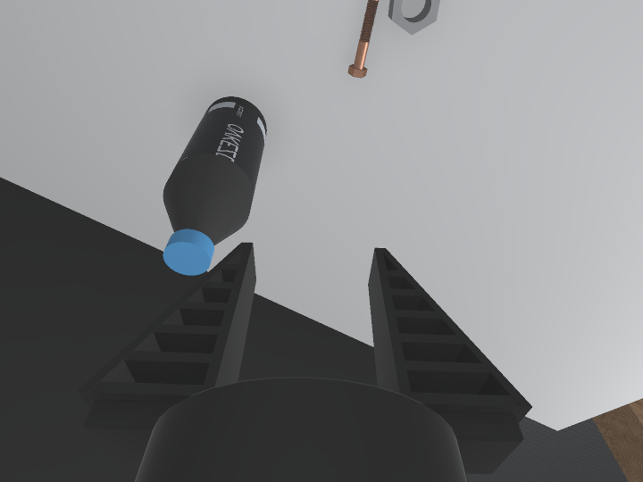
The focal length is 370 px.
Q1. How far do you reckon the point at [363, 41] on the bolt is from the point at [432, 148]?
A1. 142 millimeters.

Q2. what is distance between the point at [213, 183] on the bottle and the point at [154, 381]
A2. 195 millimeters.

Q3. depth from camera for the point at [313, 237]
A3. 502 millimeters.

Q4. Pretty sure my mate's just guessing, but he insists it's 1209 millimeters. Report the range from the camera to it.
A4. 502 millimeters.

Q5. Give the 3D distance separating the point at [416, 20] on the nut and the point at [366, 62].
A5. 57 millimeters.

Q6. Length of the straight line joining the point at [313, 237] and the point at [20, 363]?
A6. 502 millimeters.

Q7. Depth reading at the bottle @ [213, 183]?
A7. 267 millimeters.

